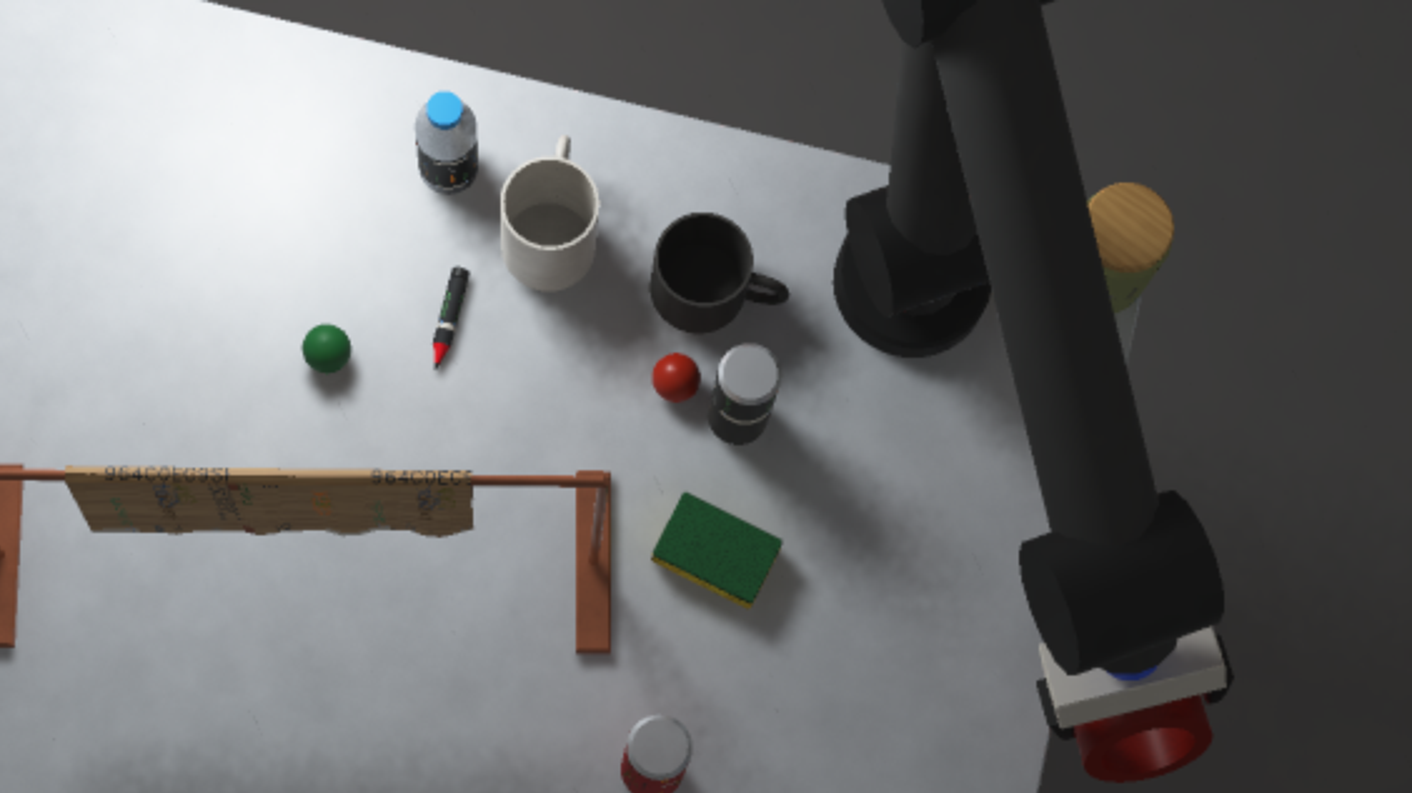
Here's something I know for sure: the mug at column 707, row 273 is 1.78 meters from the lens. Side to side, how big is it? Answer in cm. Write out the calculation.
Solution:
Distance from the camera ≈ 178.0 cm (given)
Edge pixels: (660, 314), (749, 246)
Size in the image = sqrt((749 - 660)^2 + (314 - 246)^2) = 112 px
Focal length ≈ 2680 px
Actual size = distance from the camera * size in the image / focal length = 178.0 * 112 / 2680 = 7.4 cm
